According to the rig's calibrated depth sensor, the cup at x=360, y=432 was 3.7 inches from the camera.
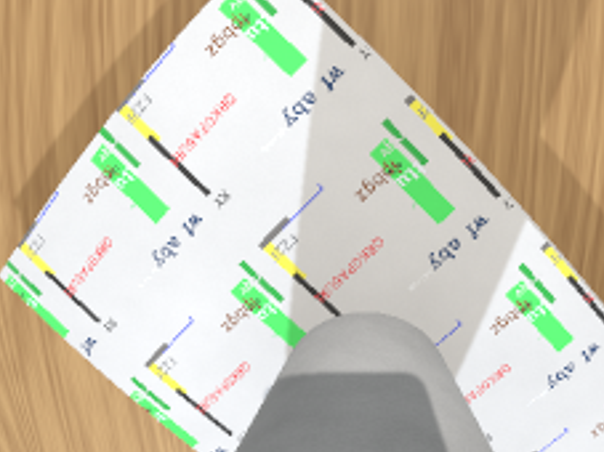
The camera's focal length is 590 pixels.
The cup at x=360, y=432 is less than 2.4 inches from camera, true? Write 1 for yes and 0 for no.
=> 0
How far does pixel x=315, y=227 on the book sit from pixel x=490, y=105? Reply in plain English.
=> Taking depth into account, pixel x=315, y=227 on the book and pixel x=490, y=105 are 2.3 inches apart.
